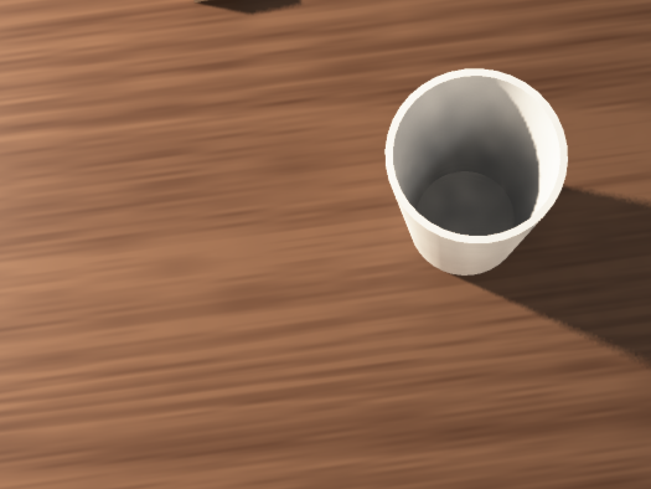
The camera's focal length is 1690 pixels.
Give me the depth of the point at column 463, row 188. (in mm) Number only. 765
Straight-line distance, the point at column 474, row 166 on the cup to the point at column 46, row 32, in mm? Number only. 209
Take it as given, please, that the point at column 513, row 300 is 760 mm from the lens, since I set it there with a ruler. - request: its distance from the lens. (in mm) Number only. 760
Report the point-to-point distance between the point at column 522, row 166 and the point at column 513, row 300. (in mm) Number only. 66
